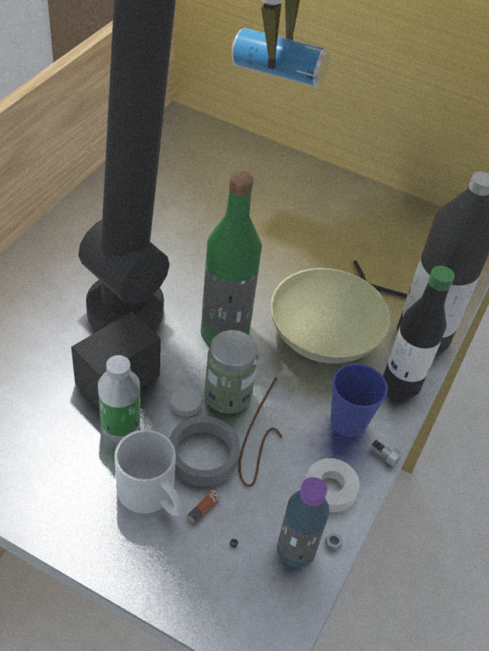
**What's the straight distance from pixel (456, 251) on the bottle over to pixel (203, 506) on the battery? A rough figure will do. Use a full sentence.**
The vector from pixel (456, 251) on the bottle to pixel (203, 506) on the battery has a length of 48 cm.

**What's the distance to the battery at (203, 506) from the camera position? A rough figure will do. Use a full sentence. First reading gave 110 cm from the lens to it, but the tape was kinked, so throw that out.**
In camera coordinates, the battery at (203, 506) has a depth of 107 cm.

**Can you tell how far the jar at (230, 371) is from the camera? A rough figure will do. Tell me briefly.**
The depth at the jar at (230, 371) is 111 cm.

